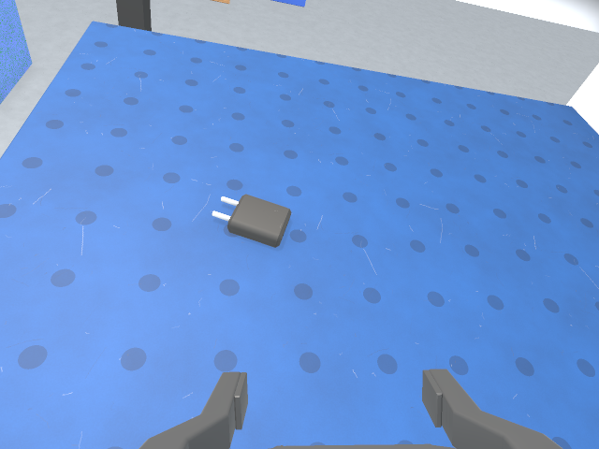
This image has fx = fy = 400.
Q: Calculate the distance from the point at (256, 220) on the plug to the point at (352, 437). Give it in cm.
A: 16.8
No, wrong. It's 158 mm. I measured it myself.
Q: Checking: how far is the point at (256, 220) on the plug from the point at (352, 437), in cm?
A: 15.8
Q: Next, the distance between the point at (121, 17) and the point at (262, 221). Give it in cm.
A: 132.6
